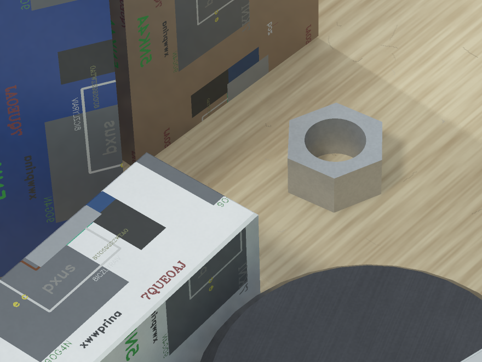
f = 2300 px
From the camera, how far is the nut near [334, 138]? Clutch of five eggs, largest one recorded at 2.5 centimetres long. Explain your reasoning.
Real size ≈ 2.6 cm
Endpoints: (287, 157), (382, 157)
Size in pixels = 382 - 287 = 95 px
Depth = focal length · real size / size in pixels = 2300 · 2.6 / 95 = 62.9 cm
